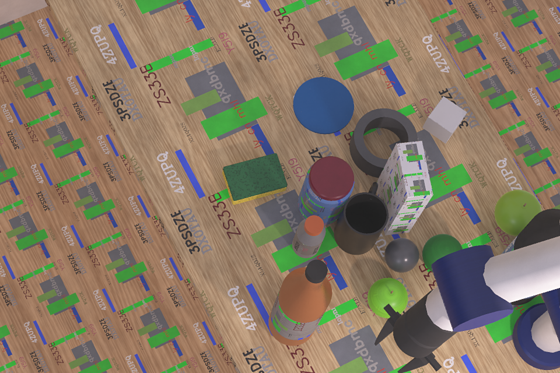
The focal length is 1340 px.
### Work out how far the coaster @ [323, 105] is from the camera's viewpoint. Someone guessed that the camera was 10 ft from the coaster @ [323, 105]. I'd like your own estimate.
7.5 ft.

